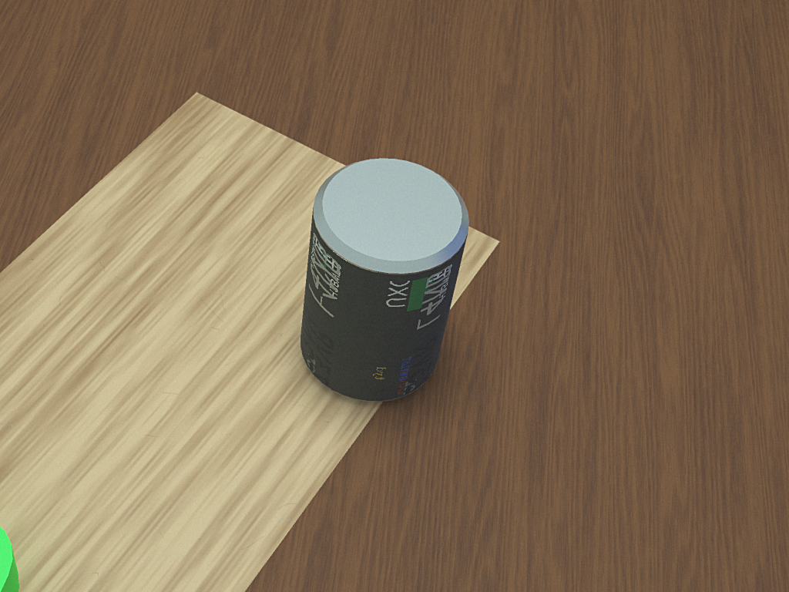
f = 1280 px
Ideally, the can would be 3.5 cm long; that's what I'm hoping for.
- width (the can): 7.2 cm
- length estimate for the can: 12.5 cm
